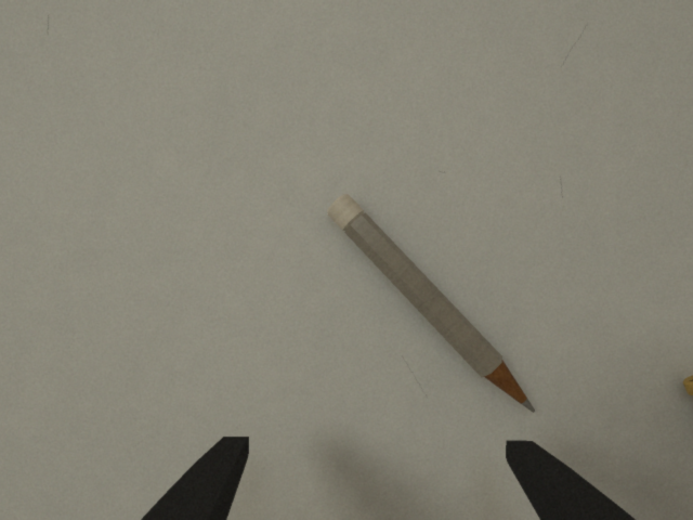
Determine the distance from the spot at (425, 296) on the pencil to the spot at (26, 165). Around 6.3 inches, point to point.
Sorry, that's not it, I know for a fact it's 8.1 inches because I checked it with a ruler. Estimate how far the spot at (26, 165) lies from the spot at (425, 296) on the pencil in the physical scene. 8.1 inches
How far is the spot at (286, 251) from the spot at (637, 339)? It comes to 6.9 inches.
